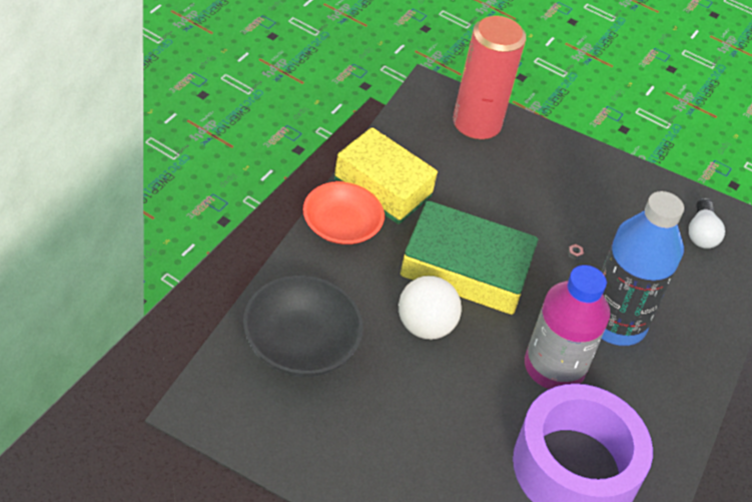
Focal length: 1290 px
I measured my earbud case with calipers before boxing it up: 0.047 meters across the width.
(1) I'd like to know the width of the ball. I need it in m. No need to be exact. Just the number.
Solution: 0.05
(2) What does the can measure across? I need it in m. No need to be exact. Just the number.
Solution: 0.05
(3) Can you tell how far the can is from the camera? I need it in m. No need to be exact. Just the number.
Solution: 1.31
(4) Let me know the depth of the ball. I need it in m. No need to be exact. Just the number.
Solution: 1.15
